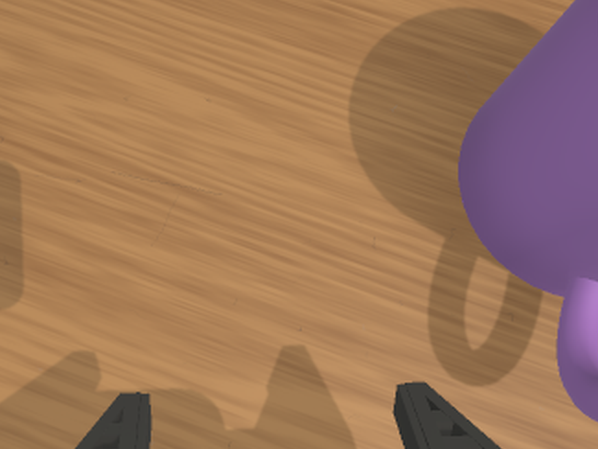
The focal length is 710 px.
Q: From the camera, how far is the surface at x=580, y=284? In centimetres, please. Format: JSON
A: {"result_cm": 19.5}
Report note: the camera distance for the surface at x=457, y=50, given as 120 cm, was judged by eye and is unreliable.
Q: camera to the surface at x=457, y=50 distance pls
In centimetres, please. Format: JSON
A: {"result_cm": 23.5}
